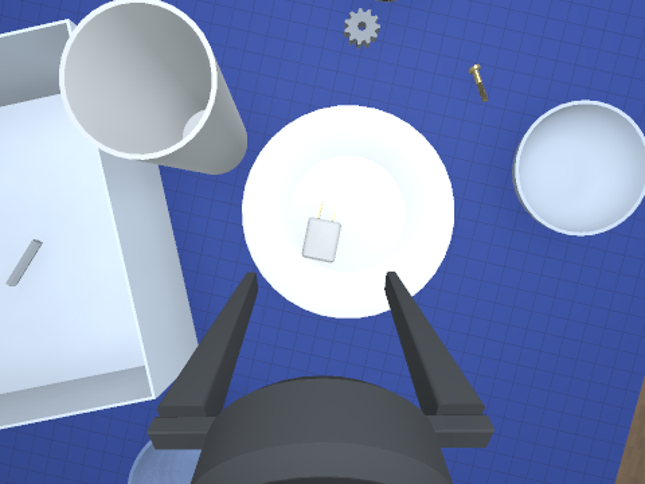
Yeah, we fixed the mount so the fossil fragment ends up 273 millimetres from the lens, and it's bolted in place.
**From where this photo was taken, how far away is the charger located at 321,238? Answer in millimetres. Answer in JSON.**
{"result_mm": 254}

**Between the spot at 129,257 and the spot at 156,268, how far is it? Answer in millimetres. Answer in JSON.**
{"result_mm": 31}

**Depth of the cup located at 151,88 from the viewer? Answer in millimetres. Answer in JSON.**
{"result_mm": 219}

